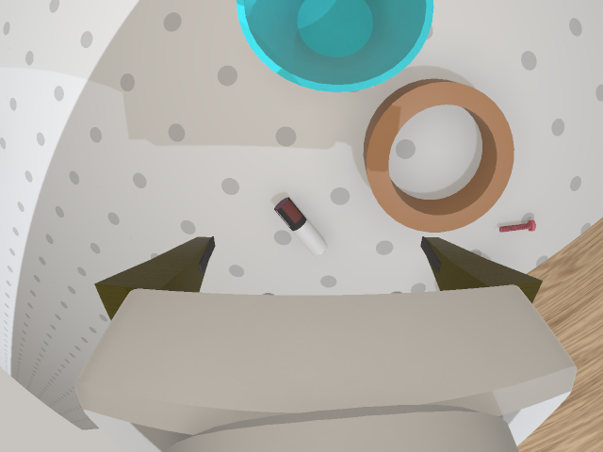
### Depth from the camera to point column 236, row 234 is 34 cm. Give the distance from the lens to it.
I'll go with the given 34 cm.

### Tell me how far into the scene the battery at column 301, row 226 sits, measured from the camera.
The depth is 30.5 cm.

